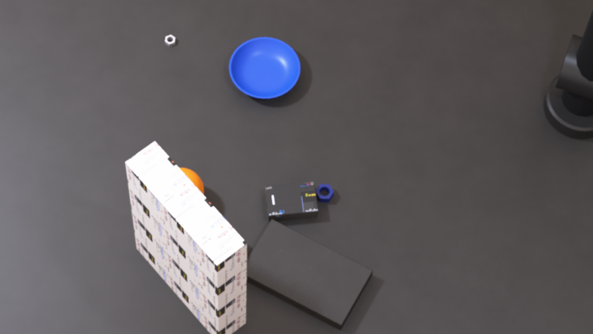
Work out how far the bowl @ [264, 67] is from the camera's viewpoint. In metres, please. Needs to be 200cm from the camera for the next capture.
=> Estimated at 2.67 metres.
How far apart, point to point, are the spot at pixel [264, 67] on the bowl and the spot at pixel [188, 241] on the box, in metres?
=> About 0.52 metres.
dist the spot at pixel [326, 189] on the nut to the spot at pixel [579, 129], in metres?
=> About 0.42 metres apart.
